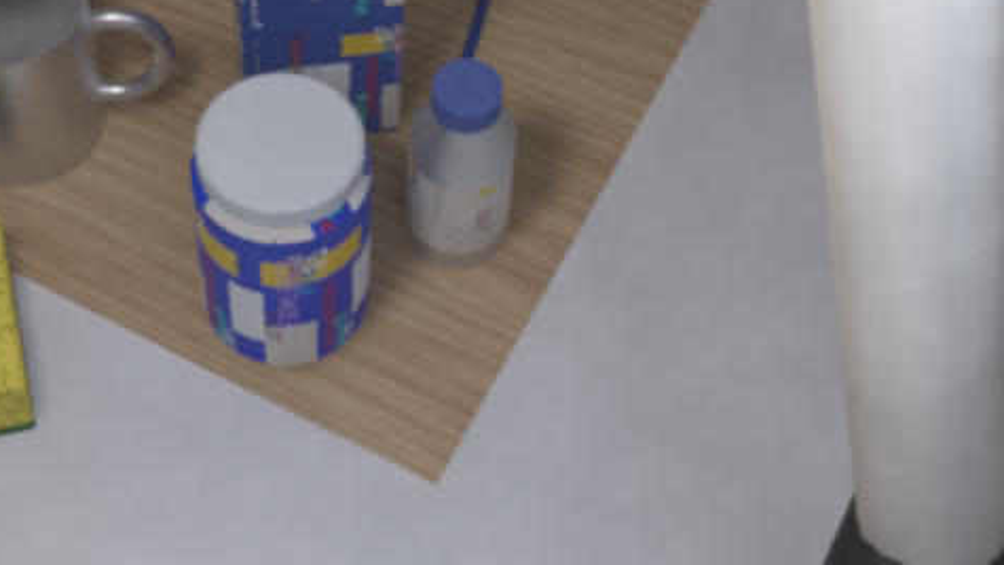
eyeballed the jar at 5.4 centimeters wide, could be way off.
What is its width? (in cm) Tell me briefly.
Close to 7.1 centimeters.

